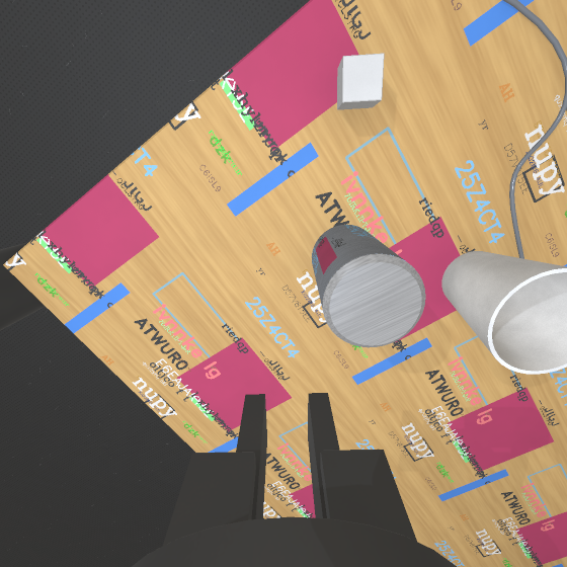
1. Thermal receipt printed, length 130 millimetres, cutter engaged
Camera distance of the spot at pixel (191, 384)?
365 millimetres
